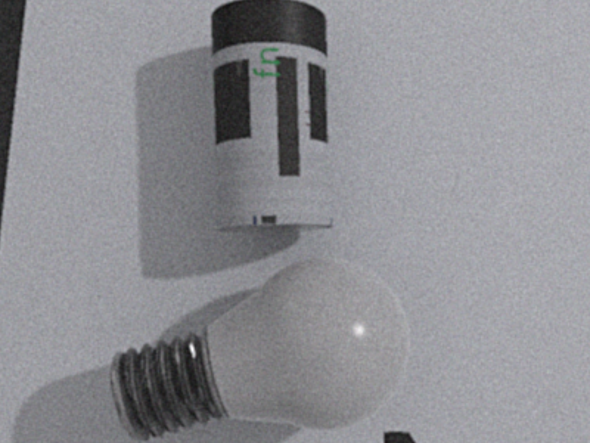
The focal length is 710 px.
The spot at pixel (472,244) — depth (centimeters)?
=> 22.1 cm
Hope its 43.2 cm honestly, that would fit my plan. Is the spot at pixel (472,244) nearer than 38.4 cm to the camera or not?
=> yes
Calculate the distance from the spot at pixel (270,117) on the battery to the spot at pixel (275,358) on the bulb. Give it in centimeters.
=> 6.3 cm
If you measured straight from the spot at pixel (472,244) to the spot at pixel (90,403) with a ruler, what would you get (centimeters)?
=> 12.7 cm
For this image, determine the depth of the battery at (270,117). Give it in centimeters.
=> 19.2 cm
